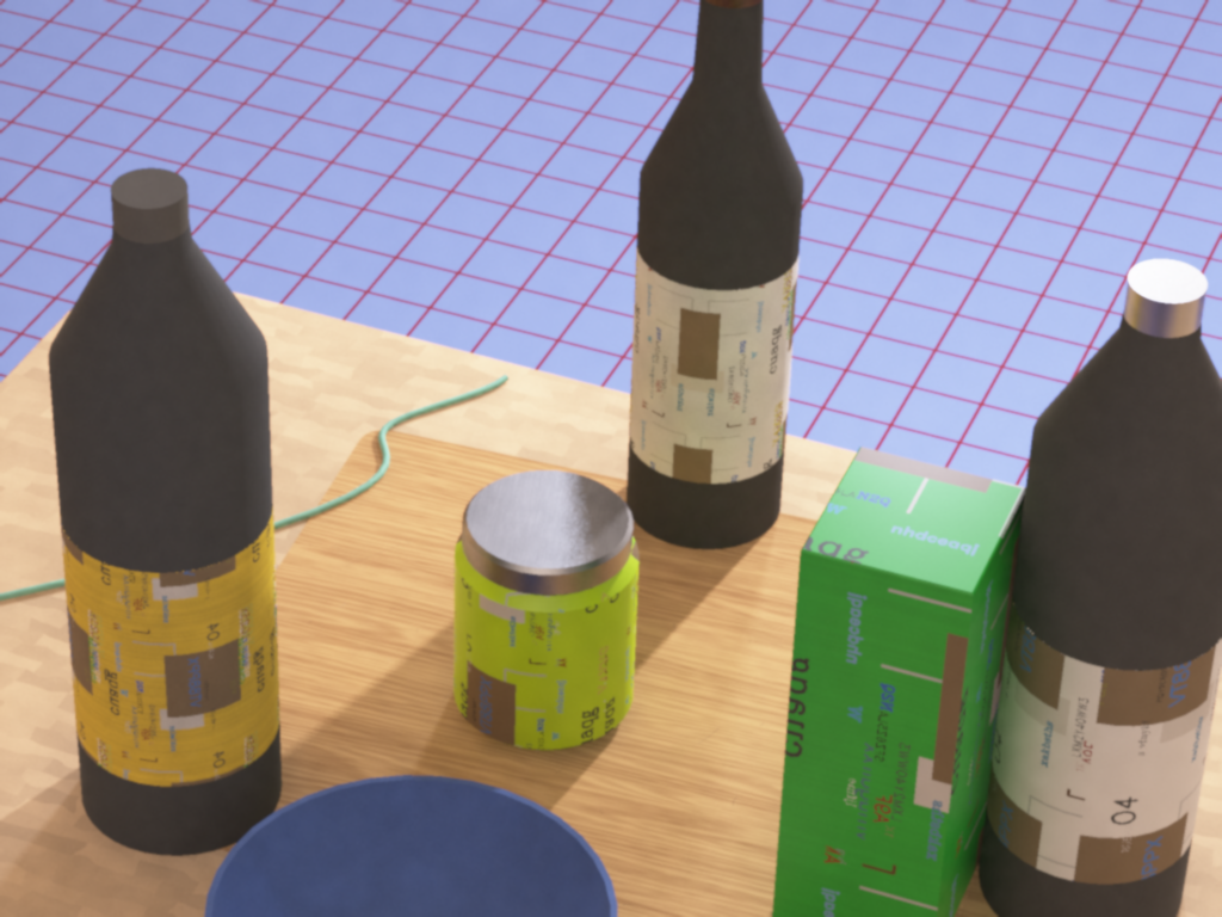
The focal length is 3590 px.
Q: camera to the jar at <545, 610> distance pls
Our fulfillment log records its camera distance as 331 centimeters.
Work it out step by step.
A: Depth ≈ 331.0 cm (your figure)
So the depth is 331.0 cm.
